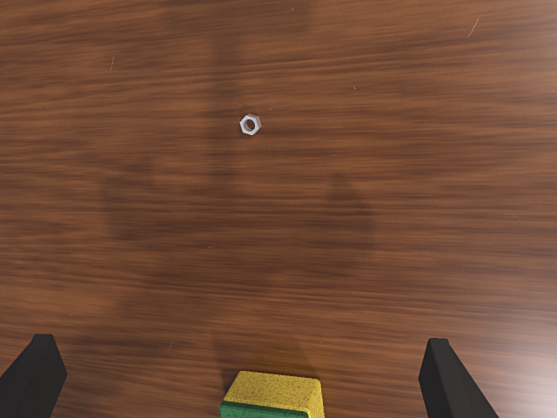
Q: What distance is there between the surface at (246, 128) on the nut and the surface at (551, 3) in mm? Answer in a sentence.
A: It's about 152 mm.
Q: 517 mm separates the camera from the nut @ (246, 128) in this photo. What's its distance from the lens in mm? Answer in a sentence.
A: The depth is 517 mm.
